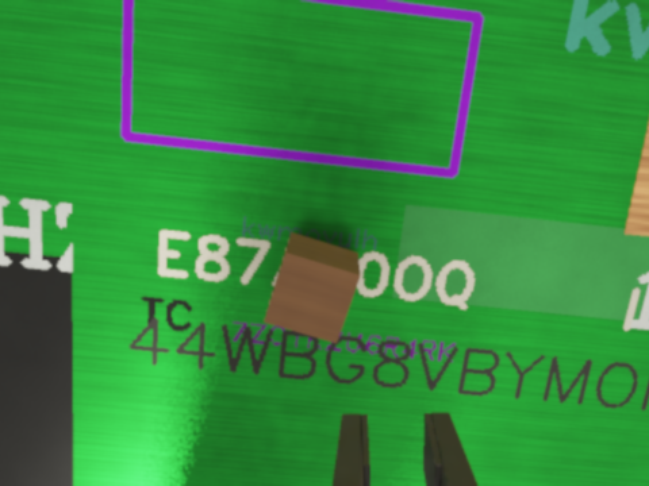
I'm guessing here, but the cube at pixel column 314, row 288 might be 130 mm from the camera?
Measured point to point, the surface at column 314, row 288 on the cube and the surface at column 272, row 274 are 34 mm apart.
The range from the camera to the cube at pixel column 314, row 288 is 227 mm.
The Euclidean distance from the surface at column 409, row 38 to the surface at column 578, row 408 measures 177 mm.
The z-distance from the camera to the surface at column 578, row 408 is 272 mm.
